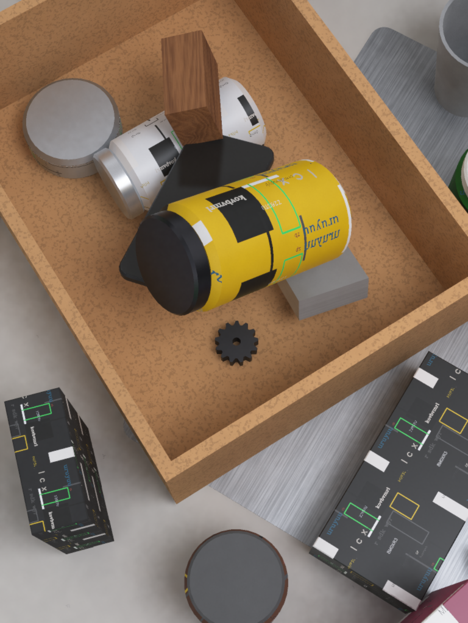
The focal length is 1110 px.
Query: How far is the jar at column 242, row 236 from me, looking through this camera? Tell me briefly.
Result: Close to 76.8 cm.
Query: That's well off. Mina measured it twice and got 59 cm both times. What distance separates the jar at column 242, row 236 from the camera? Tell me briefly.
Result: Depth: 59 cm.
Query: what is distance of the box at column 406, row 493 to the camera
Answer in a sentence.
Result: The depth is 64.5 cm.
